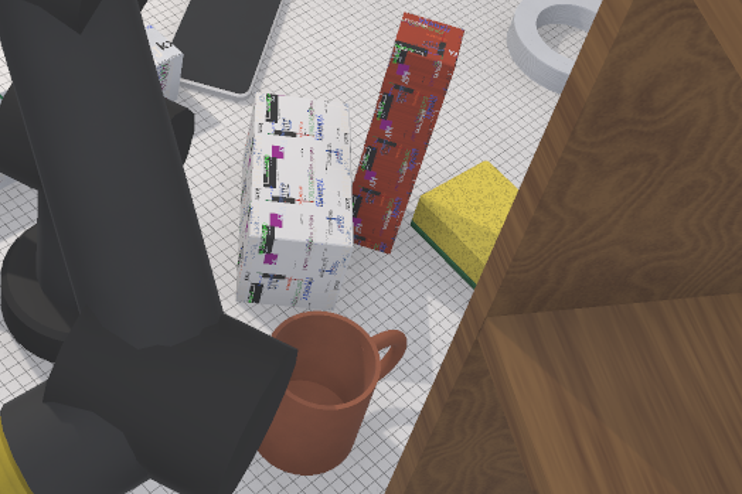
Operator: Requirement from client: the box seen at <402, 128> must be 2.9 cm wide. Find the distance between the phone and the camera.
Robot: approximately 103.8 cm
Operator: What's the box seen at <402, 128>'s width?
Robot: approximately 4 cm
